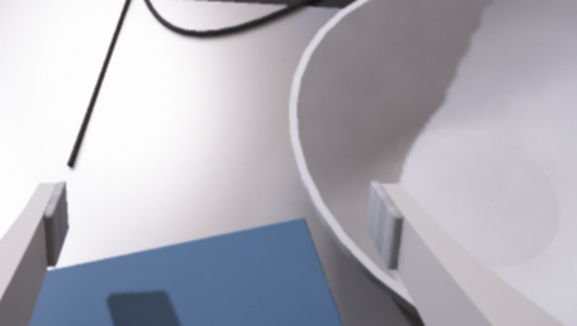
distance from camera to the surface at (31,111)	0.308 meters
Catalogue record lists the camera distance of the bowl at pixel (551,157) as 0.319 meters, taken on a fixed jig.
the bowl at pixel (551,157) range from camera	0.319 meters
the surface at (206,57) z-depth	0.339 meters
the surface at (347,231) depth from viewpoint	0.266 meters
